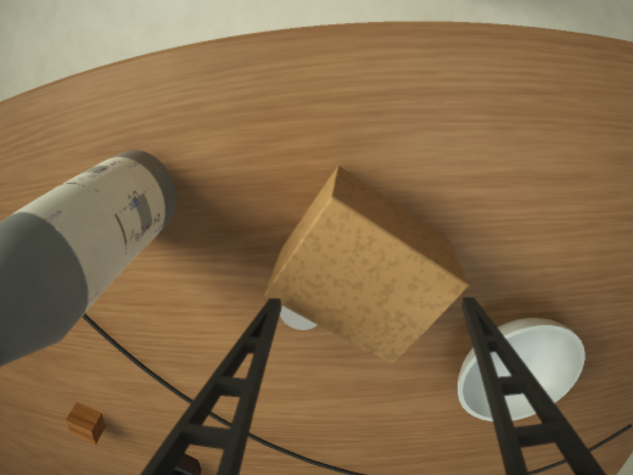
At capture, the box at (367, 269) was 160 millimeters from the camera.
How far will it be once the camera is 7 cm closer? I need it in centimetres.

9 cm

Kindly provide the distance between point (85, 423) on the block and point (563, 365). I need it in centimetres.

38.4 cm

